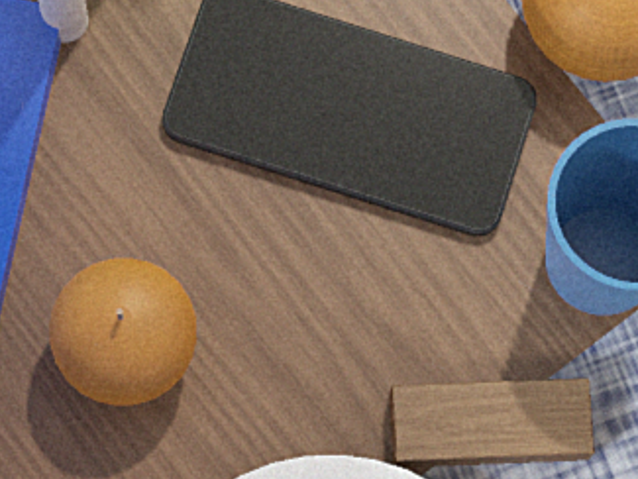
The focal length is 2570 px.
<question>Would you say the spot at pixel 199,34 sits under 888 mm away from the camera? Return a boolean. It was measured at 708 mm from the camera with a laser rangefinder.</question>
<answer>True.</answer>
